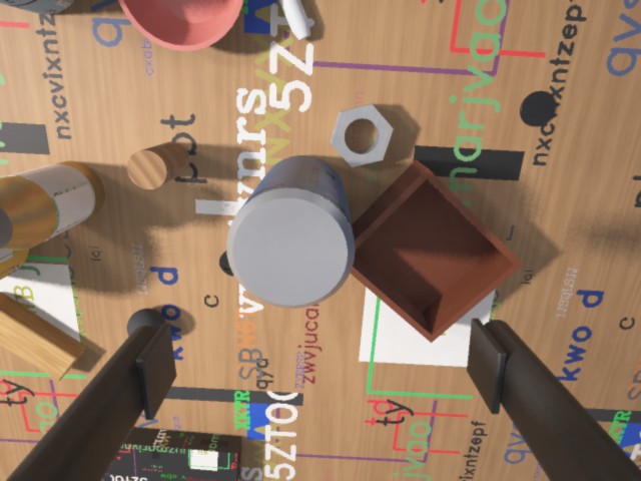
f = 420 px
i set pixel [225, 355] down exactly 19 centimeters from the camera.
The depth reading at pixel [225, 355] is 19 centimeters.
